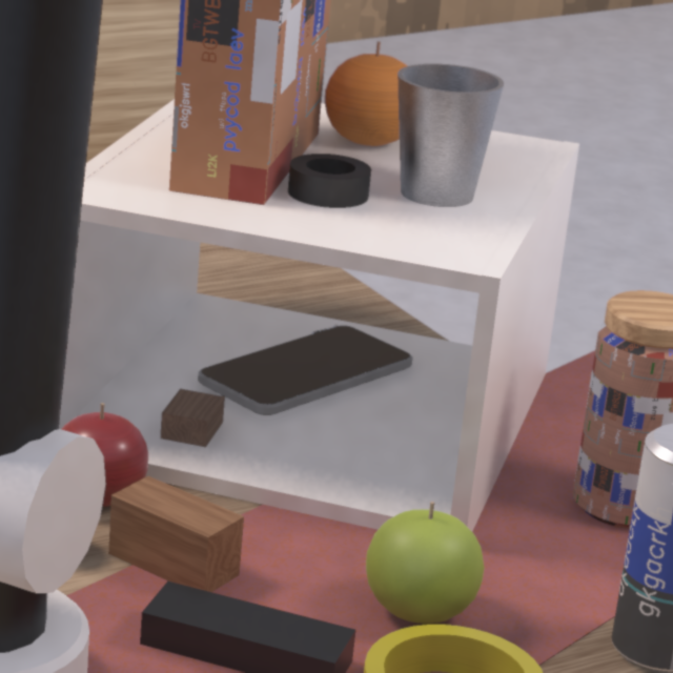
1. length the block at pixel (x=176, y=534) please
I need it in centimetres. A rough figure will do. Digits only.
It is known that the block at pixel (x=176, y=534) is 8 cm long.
8
